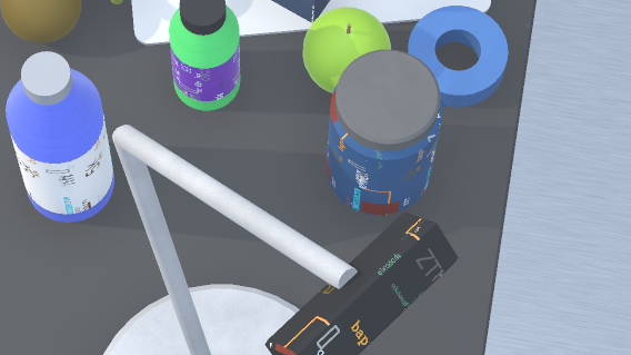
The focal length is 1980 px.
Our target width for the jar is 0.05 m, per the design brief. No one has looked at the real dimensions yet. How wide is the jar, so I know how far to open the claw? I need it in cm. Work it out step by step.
Depth ≈ 126.4 cm
Endpoints: (329, 126), (437, 138)
Span in the image = √((437 - 329)² + (138 - 126)²) = 109 px
Actual span = depth × span in the image / focal length = 126.4 × 109 / 1980 = 7.0 cm
